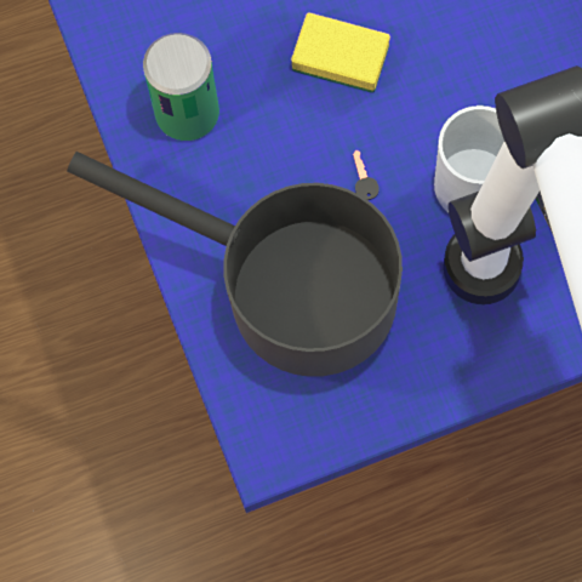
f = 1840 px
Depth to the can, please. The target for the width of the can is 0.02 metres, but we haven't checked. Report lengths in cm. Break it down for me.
Actual span: about 6.3 cm
Endpoints: (151, 94), (213, 79)
Span in the image = sqrt((213 - 151)^2 + (94 - 79)^2) = 64 px
Depth = focal length * actual span / span in the image = 1840 * 6.3 / 64 = 181.1 cm
